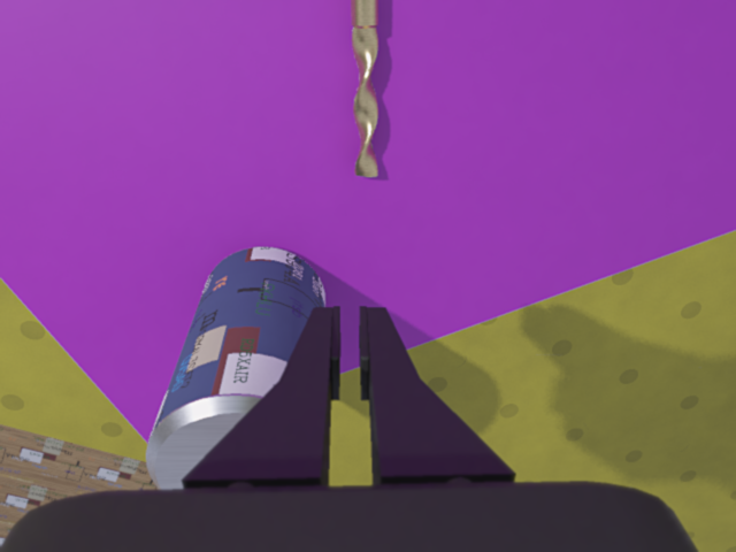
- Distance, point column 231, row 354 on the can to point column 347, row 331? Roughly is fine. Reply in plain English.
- It comes to 5 in.
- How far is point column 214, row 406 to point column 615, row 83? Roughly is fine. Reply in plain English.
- About 9 in, straight-line.
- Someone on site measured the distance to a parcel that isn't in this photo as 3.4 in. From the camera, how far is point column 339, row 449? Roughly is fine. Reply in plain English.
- Estimated at 14 in.
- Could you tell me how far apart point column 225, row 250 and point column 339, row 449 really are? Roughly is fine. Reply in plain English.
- I get 7 in.
